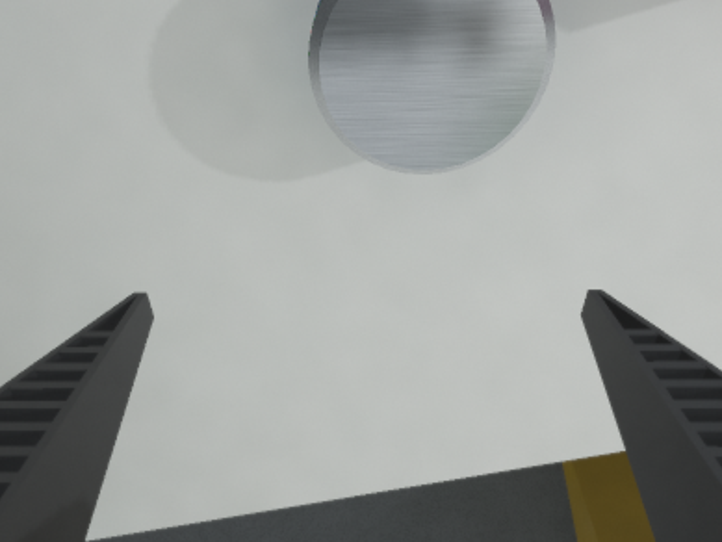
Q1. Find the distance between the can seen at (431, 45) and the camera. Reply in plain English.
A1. About 20 centimeters.

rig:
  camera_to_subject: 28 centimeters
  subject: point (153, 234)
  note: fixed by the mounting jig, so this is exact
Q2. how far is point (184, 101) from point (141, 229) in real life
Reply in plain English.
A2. I get 7 centimeters.

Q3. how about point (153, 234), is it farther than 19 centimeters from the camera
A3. yes

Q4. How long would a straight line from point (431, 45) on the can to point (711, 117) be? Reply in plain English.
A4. 13 centimeters

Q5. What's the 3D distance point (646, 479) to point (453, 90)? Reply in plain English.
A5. 14 centimeters

